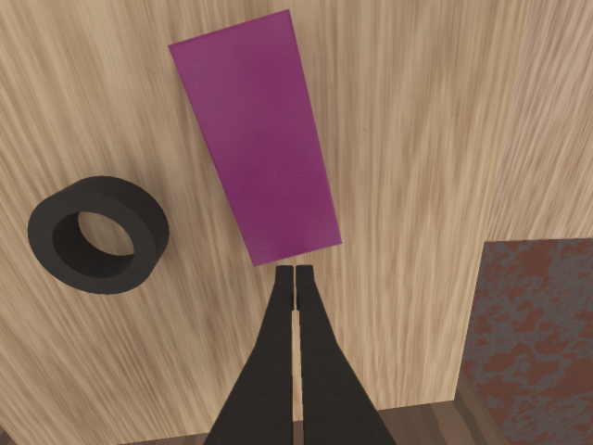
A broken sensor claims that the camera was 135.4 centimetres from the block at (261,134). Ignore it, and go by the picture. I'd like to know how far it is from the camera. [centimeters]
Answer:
11 centimetres.
